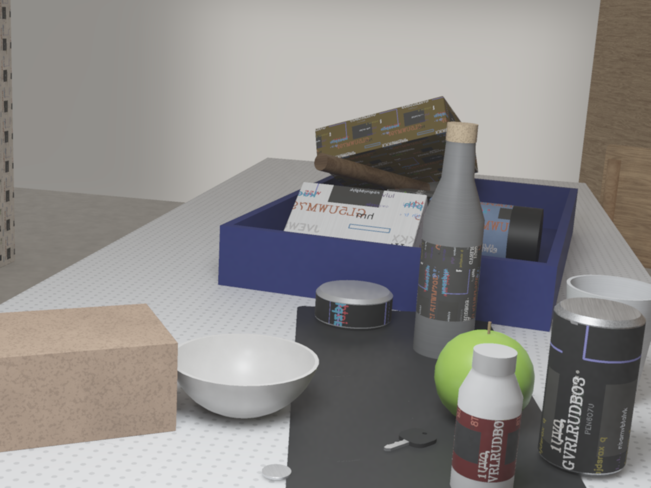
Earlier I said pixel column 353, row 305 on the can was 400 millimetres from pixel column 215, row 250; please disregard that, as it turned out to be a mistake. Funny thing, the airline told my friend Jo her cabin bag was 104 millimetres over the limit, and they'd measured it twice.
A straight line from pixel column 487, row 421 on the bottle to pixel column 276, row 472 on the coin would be 155 millimetres long.
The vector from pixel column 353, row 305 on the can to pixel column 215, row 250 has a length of 383 millimetres.
